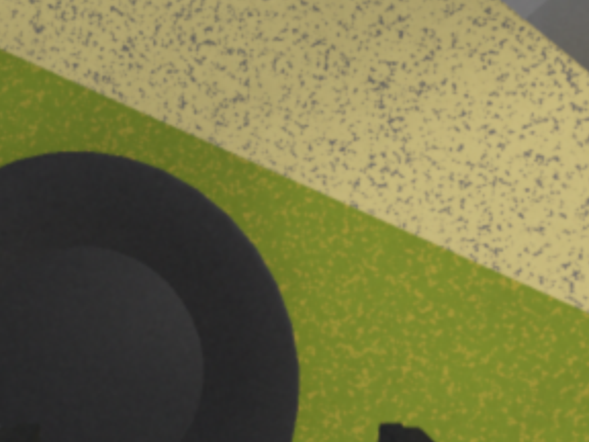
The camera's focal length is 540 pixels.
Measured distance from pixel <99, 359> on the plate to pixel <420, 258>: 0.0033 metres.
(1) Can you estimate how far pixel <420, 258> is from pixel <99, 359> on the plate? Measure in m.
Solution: About 0.162 metres, going by the photo. Is 0.0033 metres a typo?
